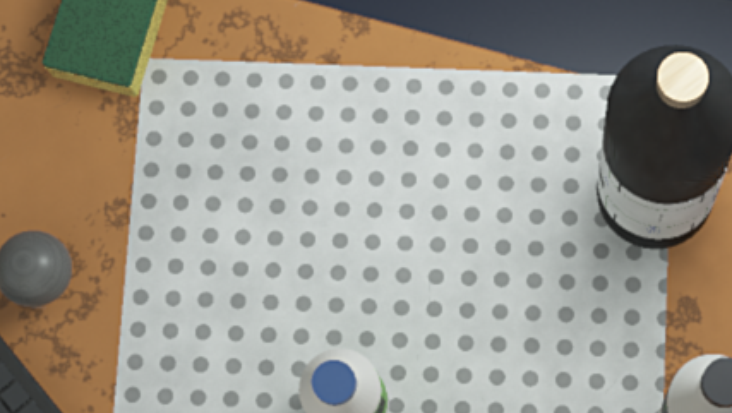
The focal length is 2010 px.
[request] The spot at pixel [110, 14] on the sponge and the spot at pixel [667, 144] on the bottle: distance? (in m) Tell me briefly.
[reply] ~0.5 m
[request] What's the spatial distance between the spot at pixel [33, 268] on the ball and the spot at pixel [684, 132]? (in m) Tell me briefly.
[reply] Roughly 0.5 m.
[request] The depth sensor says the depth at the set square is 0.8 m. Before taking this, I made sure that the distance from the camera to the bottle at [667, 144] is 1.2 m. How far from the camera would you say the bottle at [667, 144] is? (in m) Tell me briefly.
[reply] No need to estimate: it's 1.2 m.
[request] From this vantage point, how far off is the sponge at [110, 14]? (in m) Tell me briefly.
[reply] The depth is 1.5 m.
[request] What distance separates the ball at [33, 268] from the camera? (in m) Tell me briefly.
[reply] It's 1.4 m away.
